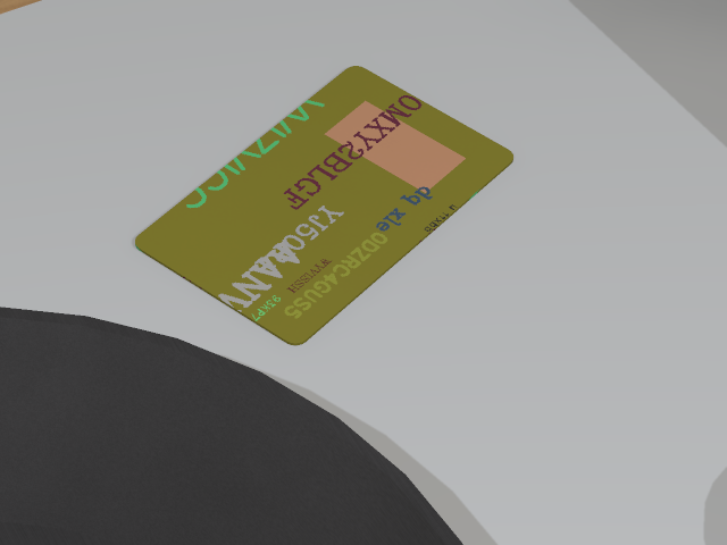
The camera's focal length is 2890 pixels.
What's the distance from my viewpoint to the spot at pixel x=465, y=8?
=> 77.1cm
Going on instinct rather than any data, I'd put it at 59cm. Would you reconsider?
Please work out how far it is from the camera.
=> 77.1cm
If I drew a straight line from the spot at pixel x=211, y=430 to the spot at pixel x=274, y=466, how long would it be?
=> 1.7cm
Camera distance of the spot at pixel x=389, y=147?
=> 73.2cm
